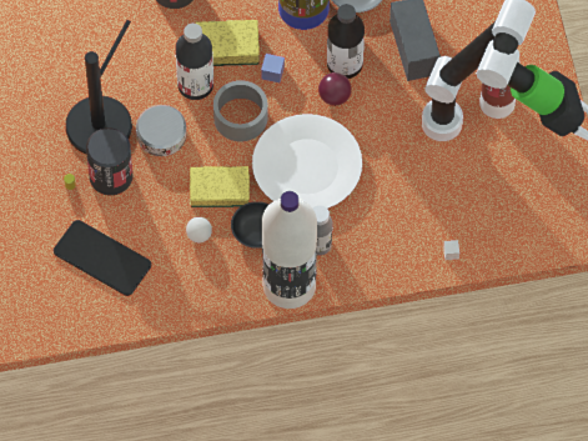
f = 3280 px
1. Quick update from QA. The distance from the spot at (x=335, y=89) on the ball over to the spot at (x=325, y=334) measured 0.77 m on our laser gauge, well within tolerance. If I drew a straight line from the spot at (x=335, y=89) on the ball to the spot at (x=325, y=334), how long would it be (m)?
0.77 m
